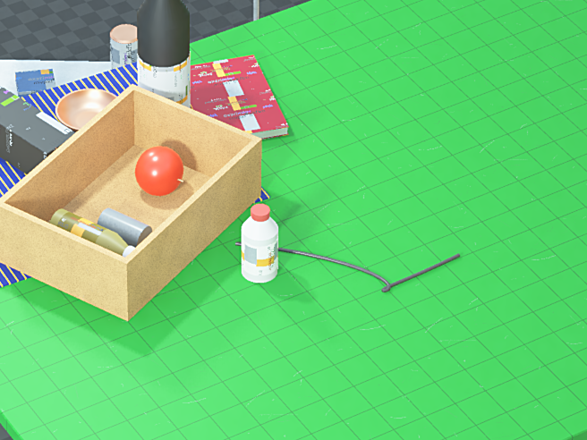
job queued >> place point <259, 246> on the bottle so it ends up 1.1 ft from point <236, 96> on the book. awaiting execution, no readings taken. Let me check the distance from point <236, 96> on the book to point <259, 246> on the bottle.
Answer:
1.5 ft
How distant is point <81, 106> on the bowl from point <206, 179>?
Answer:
0.9 ft
